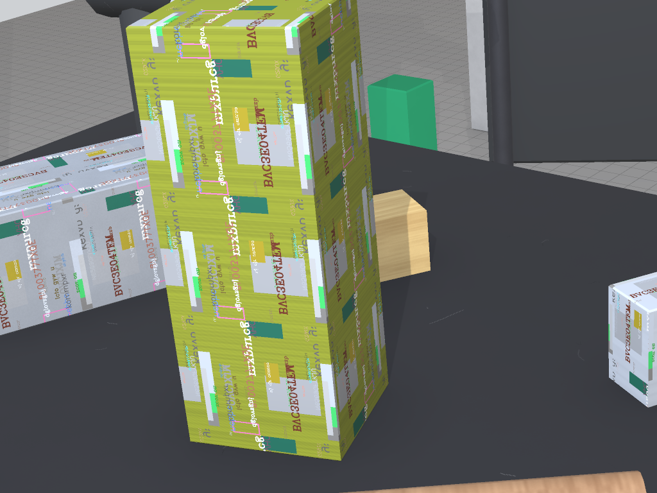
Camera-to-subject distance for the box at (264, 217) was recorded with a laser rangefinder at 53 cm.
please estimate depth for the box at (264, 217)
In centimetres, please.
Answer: The answer is 53 cm.
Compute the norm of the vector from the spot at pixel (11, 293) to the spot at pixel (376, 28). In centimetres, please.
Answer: 419.1 cm
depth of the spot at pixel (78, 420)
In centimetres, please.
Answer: Depth: 62.1 cm.
